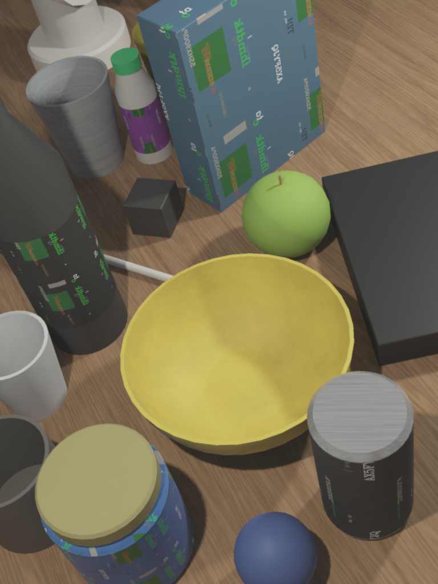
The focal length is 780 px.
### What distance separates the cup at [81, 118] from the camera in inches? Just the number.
31.9

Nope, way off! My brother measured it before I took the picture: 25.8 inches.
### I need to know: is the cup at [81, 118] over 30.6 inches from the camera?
Nope

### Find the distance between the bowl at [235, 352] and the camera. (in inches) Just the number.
21.7

